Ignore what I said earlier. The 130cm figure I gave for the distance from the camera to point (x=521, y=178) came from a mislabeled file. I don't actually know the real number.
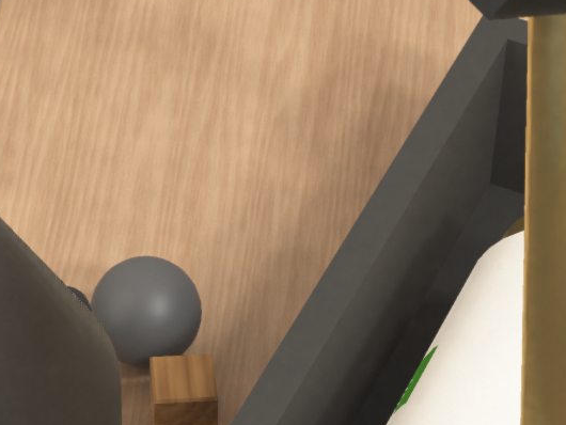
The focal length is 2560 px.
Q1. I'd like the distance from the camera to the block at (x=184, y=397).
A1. 87.4cm

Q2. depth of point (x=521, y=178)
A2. 97.7cm

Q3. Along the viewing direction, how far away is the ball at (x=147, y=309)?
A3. 88.6cm

